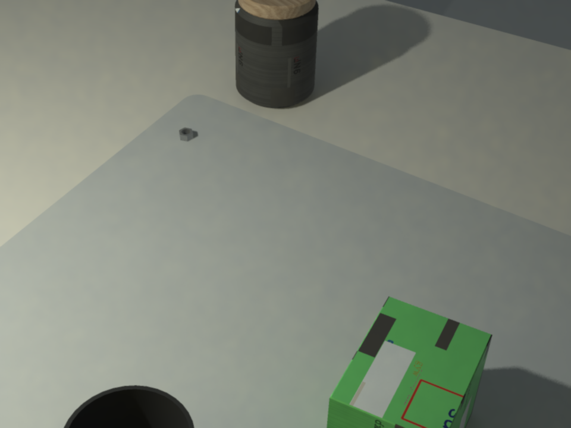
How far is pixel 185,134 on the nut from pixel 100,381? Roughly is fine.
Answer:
30 cm
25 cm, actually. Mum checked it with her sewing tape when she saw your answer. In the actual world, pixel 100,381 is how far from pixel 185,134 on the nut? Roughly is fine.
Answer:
25 cm
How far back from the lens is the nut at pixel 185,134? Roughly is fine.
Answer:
76 cm
